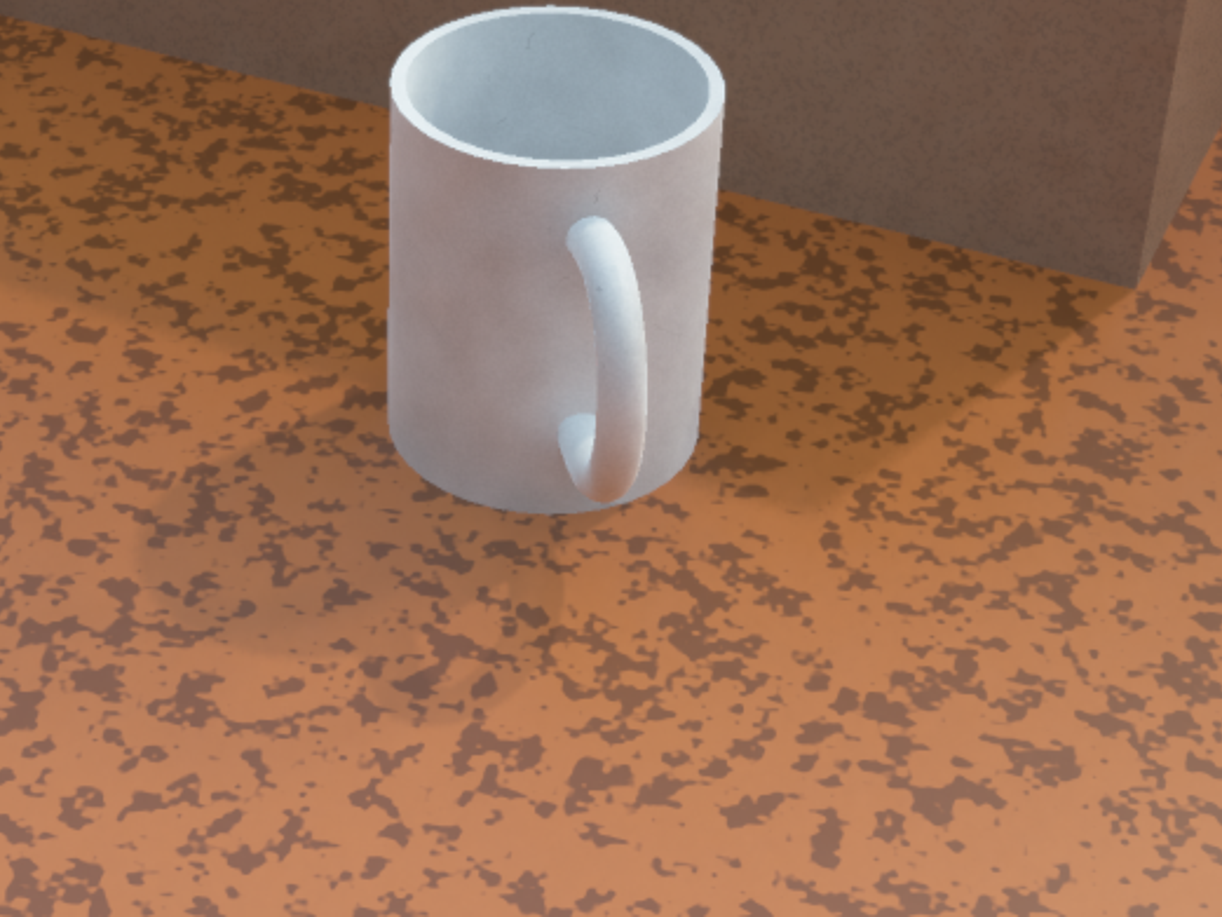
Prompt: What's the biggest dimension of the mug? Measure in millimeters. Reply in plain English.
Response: It's 109 mm long.

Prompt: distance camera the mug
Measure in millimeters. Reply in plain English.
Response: Estimated at 594 mm.

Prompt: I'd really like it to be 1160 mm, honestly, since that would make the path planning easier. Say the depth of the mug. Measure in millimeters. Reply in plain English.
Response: 594 mm, roughly.

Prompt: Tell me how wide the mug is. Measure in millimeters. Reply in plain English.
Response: My estimate is 67 mm.

